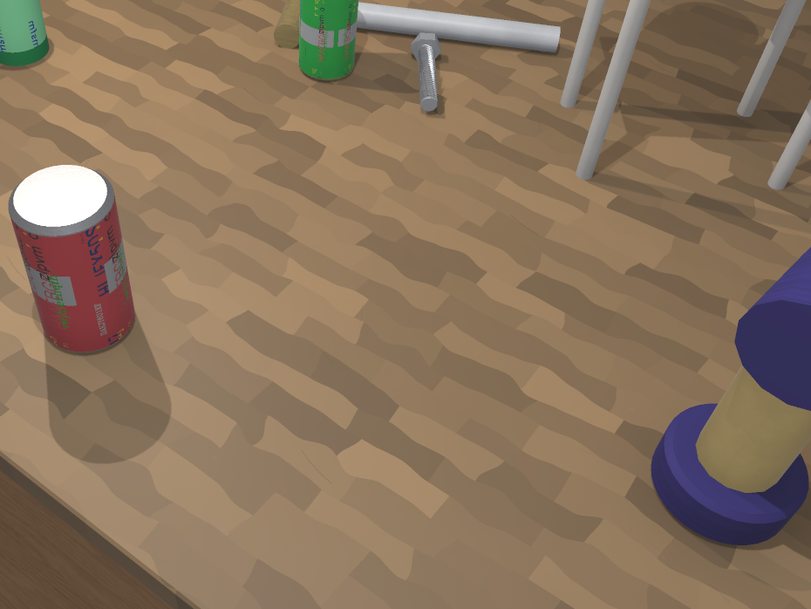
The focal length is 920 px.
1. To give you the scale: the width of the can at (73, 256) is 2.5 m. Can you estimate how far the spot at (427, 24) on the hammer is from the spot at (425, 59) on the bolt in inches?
2.4 in.
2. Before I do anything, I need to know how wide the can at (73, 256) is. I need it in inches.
That 2.5 m doesn't fit this picture. I'd estimate 2.5 in.
